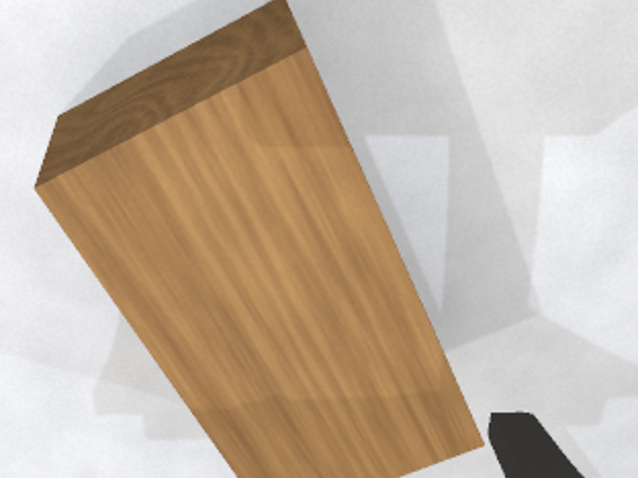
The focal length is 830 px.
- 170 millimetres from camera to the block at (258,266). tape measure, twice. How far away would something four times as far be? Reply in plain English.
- Going by the figure you gave, it's 680 millimetres.
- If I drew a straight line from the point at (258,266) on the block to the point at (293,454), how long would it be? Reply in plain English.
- I get 54 millimetres.
